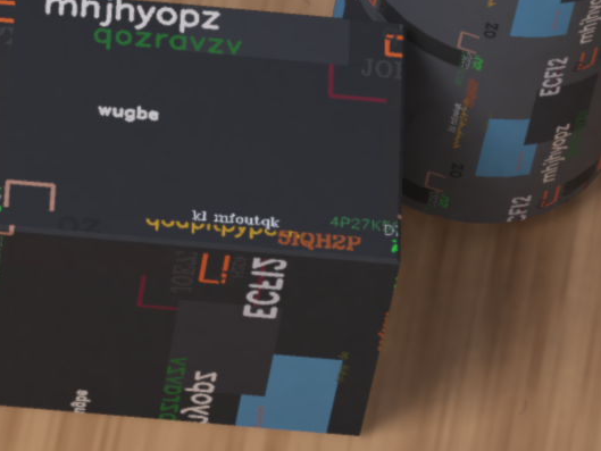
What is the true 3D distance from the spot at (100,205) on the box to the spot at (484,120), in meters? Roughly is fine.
0.1 m

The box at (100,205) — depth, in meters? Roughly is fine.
1.2 m

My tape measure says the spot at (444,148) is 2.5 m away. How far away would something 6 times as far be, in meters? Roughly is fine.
15 m

